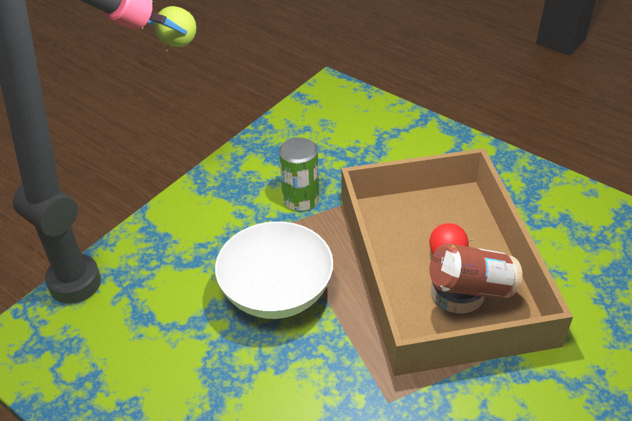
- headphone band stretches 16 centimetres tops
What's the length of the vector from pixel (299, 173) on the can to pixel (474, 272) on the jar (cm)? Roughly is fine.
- Approximately 36 centimetres
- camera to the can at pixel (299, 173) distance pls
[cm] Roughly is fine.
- Approximately 129 centimetres
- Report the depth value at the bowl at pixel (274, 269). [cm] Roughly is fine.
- Approximately 126 centimetres
